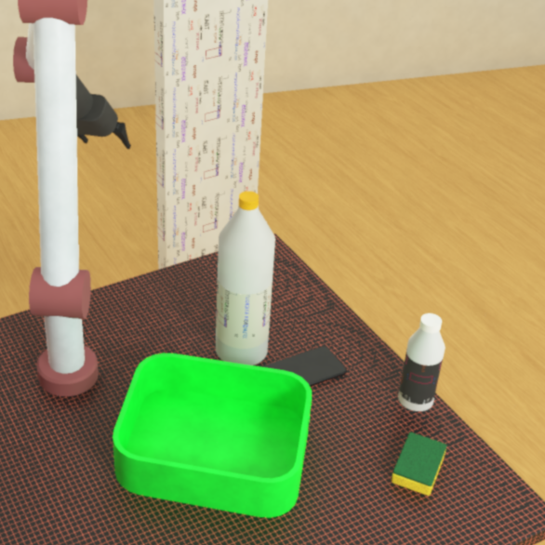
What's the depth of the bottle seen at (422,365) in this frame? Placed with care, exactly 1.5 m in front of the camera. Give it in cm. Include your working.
Distance from the camera = 150.0 cm, as given
Answer: 150.0 cm
